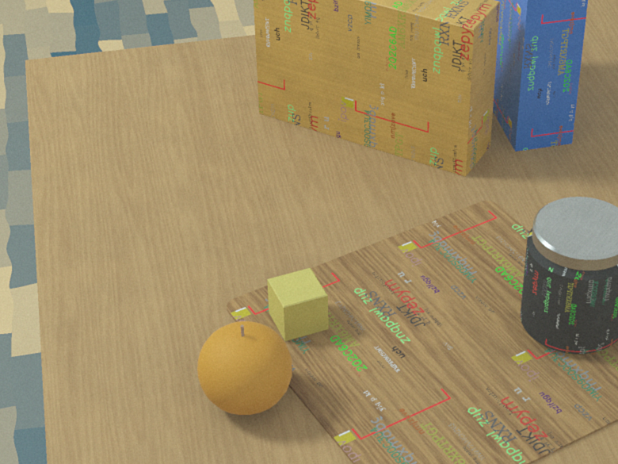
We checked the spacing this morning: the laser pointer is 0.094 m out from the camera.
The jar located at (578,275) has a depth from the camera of 1.127 m.
